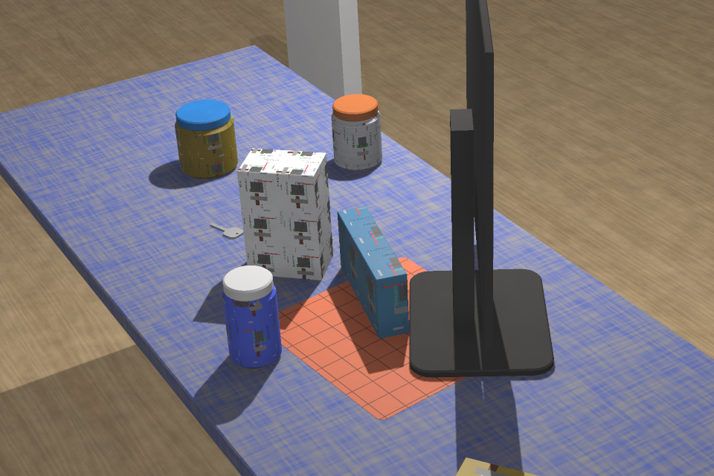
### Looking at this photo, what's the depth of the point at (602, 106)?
410.1cm

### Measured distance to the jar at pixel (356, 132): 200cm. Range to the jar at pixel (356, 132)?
200cm

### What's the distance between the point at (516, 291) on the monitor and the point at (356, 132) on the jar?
42.3cm

